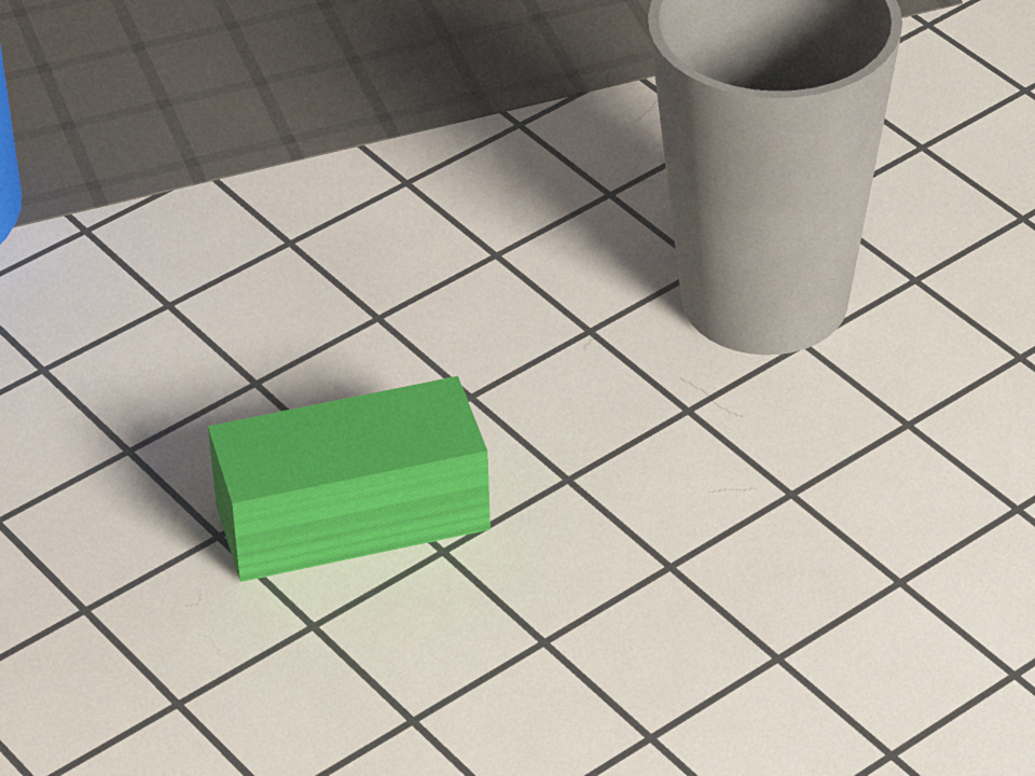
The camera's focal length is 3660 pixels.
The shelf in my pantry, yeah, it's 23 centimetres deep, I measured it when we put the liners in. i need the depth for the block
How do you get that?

True size ≈ 7.8 cm
Edge pixels: (217, 505), (486, 449)
Size in pixels = √((486 - 217)² + (505 - 449)²) = 275 px
Distance = focal length × true size / size in pixels = 3660 × 7.8 / 275 = 103.8 cm
